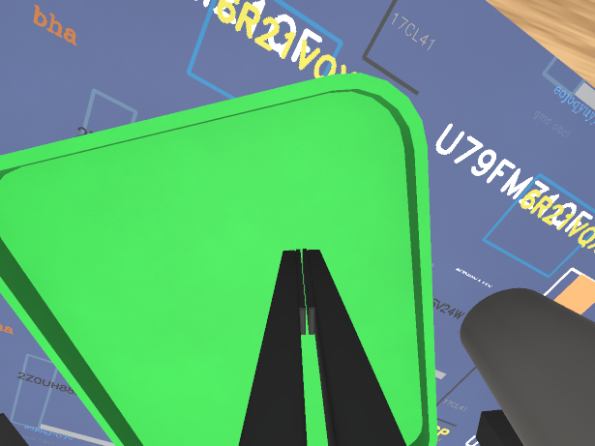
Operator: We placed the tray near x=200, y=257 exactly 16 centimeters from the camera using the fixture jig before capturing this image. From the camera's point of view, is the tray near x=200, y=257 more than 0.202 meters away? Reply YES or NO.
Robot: NO.
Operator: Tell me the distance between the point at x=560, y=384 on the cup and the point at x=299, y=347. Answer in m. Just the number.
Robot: 0.136
